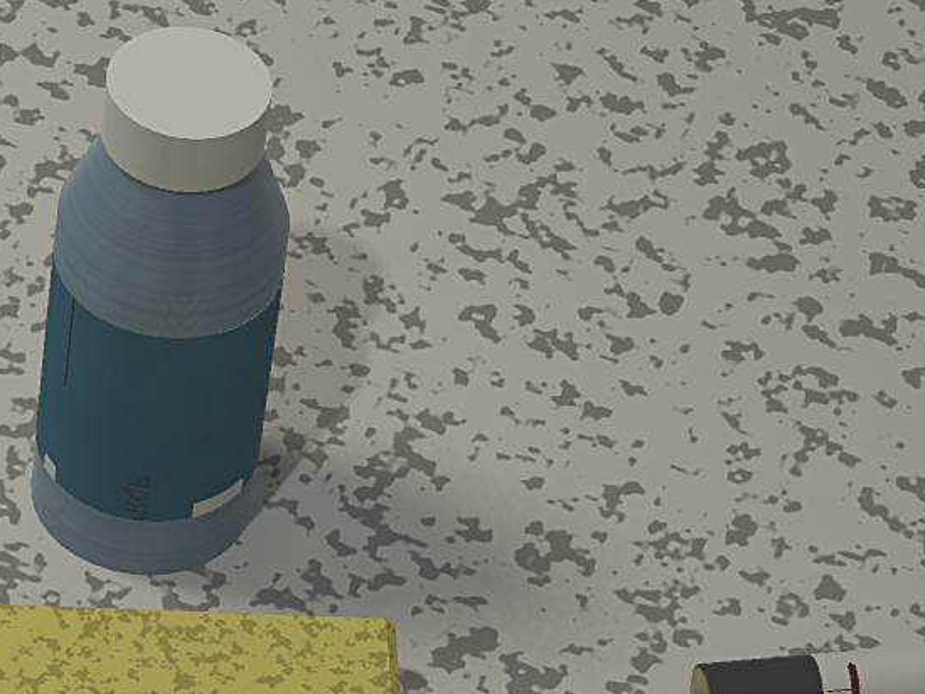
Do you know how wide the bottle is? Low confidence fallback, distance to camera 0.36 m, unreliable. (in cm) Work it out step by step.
Depth: about 102.0 cm
Edge pixels: (48, 288), (278, 313)
Apparent span = sqrt((278 - 48)^2 + (313 - 288)^2) = 231 px
Focal length: about 5520 px
Physical span = depth * apparent span / focal length = 102.0 * 231 / 5520 = 4.3 cm
